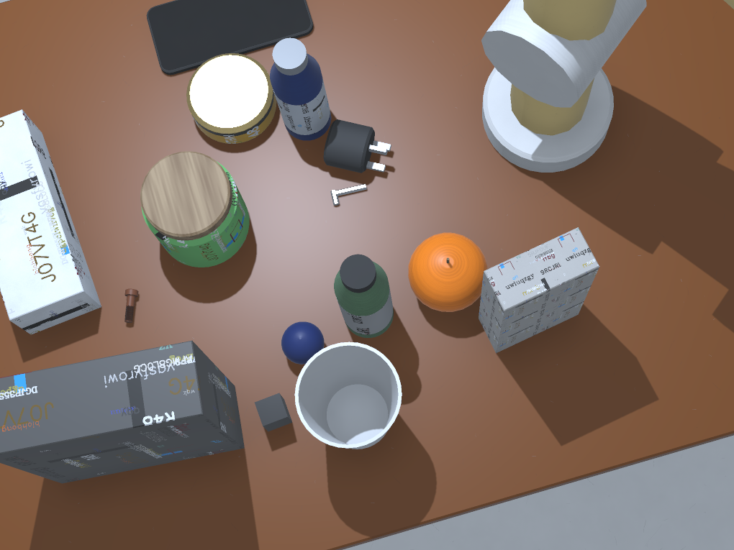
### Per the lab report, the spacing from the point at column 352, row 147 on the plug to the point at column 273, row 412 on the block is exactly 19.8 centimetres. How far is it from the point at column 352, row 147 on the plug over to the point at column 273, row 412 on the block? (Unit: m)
0.198 meters

